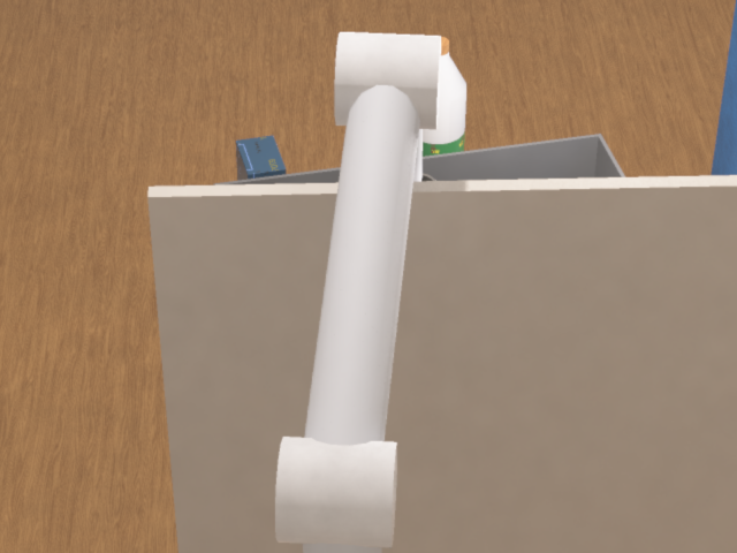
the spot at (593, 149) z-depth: 9.5 ft
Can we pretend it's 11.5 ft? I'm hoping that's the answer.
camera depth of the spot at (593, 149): 9.5 ft
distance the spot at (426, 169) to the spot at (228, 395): 2.3 ft
